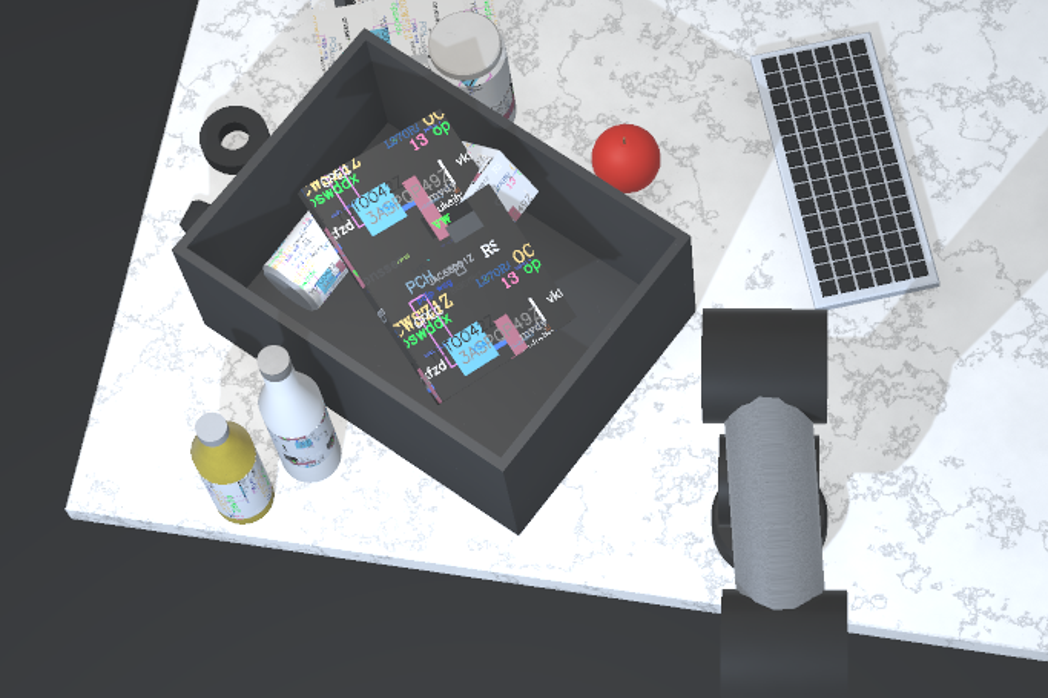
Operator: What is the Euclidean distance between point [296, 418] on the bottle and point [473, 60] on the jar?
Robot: Around 0.4 meters.
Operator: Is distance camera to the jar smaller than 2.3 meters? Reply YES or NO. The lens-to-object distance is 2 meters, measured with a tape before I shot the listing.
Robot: YES
